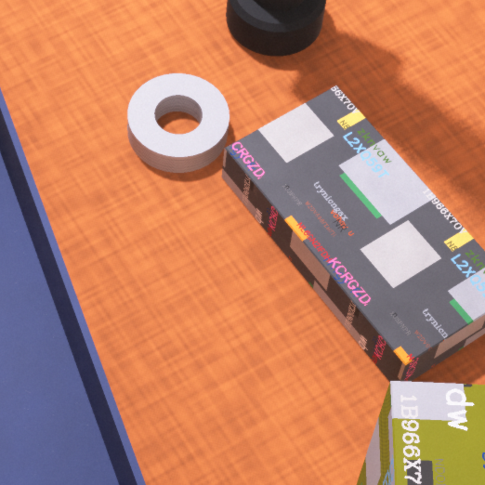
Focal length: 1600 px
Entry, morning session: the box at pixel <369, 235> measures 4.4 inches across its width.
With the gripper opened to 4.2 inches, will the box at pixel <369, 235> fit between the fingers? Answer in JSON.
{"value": false}
